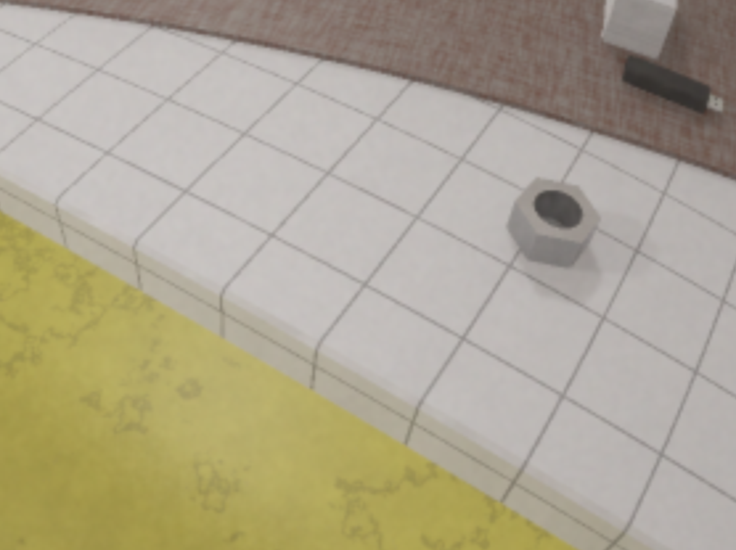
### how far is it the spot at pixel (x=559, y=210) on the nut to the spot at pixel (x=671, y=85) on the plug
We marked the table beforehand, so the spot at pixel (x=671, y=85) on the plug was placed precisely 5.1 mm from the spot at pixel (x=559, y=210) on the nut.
I think there's been a mix-up: it looks like 93 mm, not 5.1 mm.

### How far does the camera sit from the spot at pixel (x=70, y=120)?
I'd estimate 307 mm.

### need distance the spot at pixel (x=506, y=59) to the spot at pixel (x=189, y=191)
144 mm or so.

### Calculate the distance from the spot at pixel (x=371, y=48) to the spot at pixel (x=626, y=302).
It's about 141 mm.

